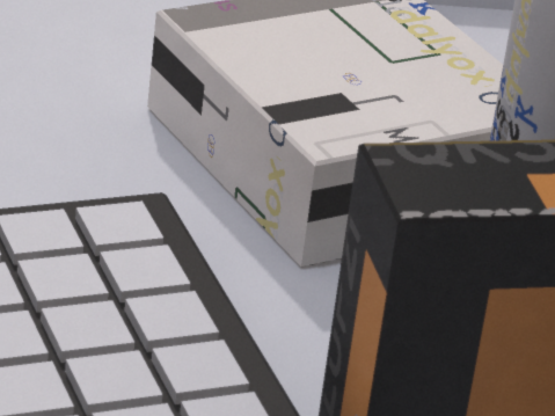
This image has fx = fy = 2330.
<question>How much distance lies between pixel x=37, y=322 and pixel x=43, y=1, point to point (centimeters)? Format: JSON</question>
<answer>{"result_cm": 18.1}</answer>
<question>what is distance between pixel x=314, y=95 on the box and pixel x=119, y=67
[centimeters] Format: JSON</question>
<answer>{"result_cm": 8.3}</answer>
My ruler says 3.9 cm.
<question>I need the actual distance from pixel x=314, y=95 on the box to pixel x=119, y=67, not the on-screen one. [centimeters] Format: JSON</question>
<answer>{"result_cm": 3.9}</answer>
